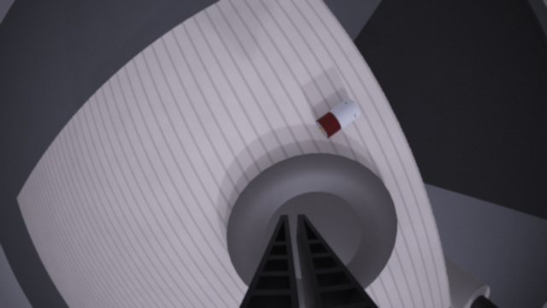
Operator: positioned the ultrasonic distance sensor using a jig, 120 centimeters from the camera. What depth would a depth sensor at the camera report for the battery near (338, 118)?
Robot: 24.6 centimeters
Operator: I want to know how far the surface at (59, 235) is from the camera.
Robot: 30.3 centimeters
